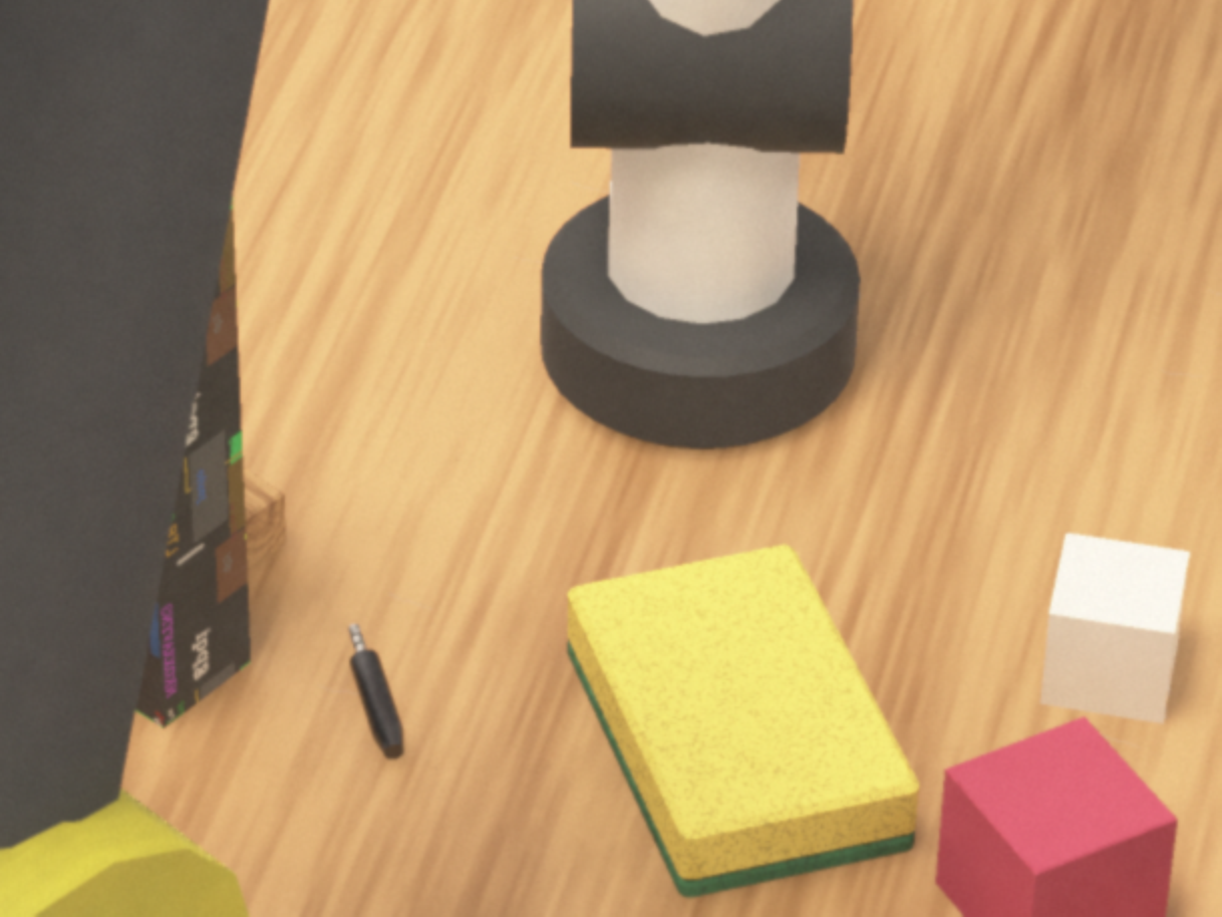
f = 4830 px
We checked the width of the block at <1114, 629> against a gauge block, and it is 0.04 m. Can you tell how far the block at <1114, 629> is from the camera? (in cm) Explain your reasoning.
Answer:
Physical span = 4.0 cm (as stated)
Endpoints: (1050, 618), (1175, 637)
Span in pixels = √((1175 − 1050)² + (637 − 618)²) = 126 px
Depth = focal length × physical span / span in pixels = 4830 × 4.0 / 126 = 153.3 cm
